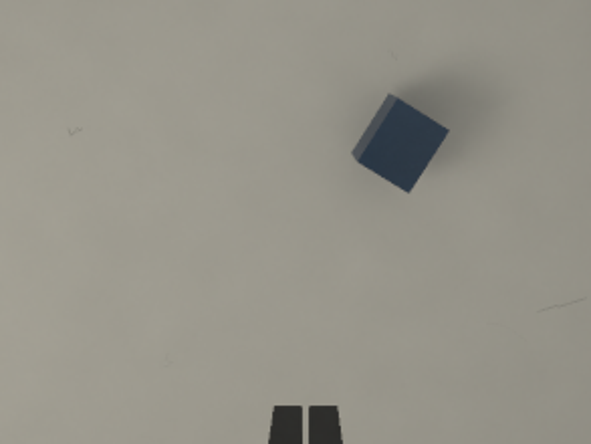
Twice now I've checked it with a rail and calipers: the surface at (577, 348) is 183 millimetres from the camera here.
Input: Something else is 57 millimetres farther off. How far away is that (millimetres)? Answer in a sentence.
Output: That comes to 240 millimetres.
